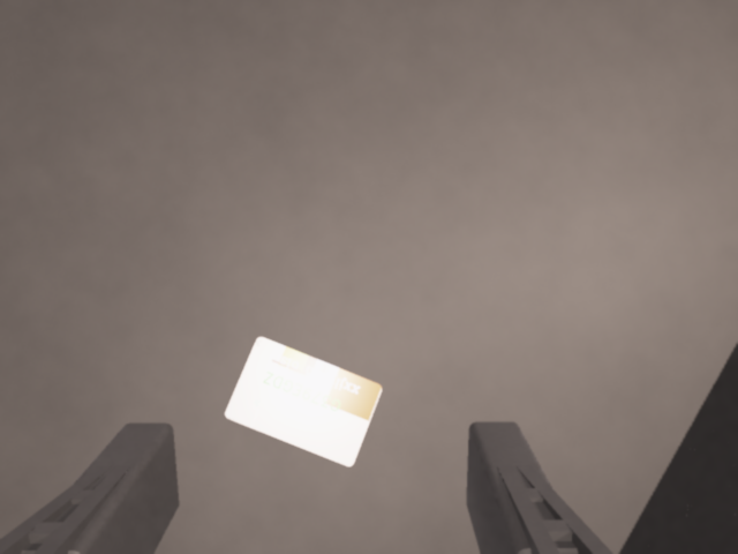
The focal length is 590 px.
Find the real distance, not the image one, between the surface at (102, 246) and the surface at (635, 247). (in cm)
35.7 cm

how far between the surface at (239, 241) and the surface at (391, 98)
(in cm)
14.4 cm

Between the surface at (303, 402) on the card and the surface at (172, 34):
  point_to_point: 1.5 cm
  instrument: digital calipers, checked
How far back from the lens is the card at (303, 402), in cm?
37.2 cm

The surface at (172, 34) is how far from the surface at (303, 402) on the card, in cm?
I think there's been a mix-up: it looks like 26.3 cm, not 1.5 cm.

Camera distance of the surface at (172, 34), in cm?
40.1 cm

